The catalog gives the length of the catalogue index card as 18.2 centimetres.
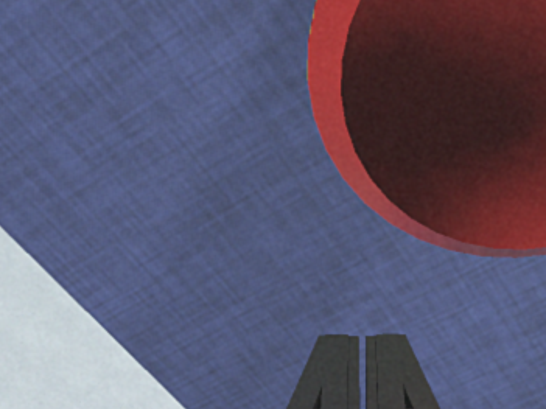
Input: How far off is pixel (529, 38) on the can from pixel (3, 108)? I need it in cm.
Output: 19.7 centimetres.
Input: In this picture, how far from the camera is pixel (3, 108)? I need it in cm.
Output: 24.2 centimetres.
